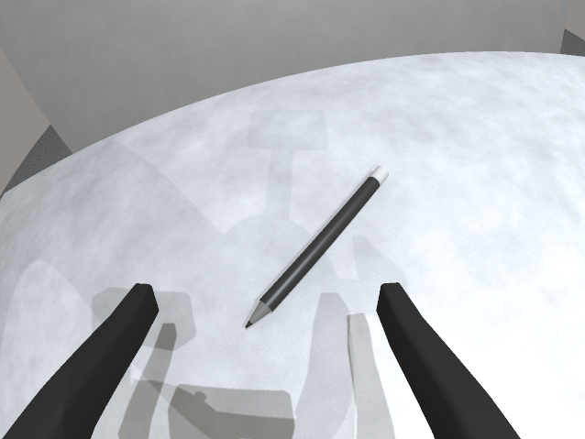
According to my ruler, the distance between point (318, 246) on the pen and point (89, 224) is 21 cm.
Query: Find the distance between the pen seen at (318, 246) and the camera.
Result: 15.2 cm
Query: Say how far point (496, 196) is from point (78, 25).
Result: 66.1 cm
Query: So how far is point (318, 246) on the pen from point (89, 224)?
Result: 21 cm
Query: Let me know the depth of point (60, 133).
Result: 53.4 cm
